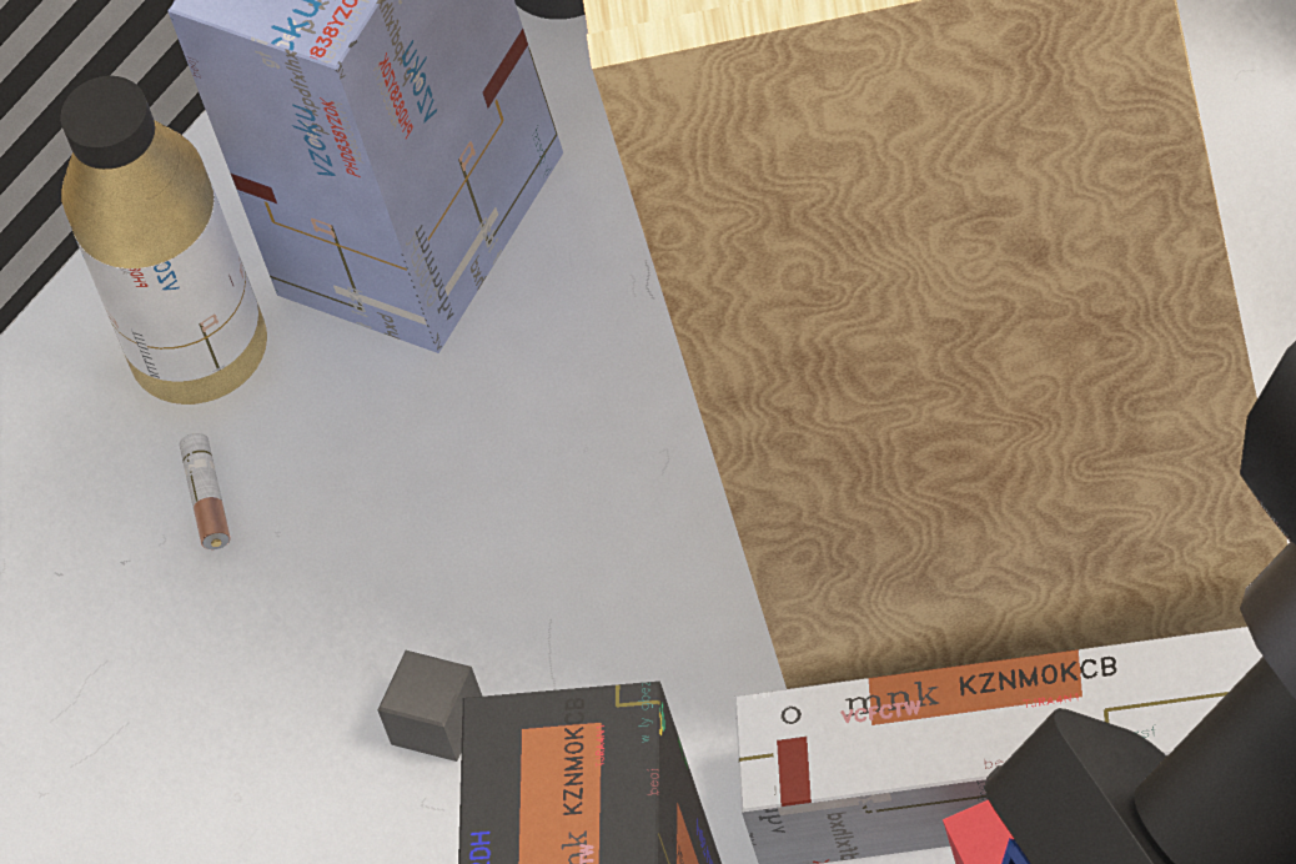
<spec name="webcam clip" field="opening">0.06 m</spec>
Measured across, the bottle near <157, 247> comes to 0.05 m.
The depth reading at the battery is 2.81 m.
